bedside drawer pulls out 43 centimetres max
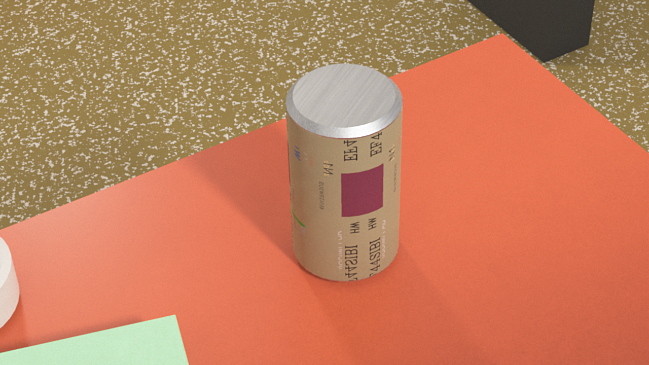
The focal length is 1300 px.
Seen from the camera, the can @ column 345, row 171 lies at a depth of 73 centimetres.
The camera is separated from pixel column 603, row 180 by 86 centimetres.
